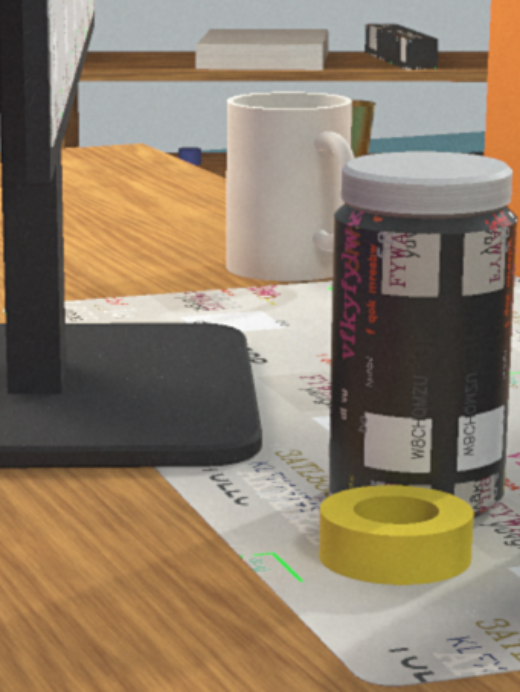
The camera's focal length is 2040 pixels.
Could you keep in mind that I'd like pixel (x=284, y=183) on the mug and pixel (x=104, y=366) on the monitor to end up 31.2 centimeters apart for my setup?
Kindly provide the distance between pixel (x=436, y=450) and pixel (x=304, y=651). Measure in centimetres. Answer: Roughly 13.5 centimetres.
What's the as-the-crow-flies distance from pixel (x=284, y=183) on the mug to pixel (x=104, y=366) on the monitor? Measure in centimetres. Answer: Roughly 25.3 centimetres.
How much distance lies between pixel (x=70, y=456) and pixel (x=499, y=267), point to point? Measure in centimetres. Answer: Roughly 20.5 centimetres.
